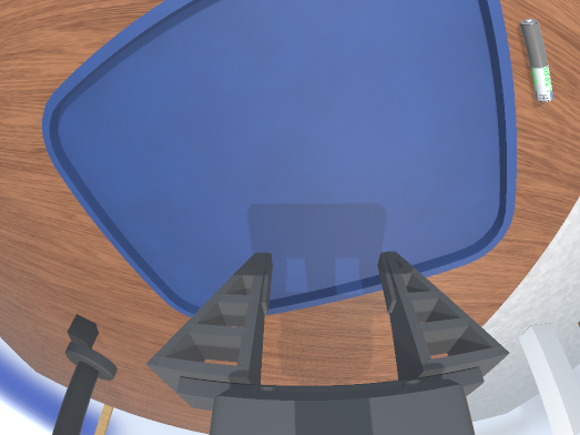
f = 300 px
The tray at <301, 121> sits 5.4in from the camera.
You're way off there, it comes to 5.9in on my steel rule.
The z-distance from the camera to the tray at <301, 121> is 5.9in.
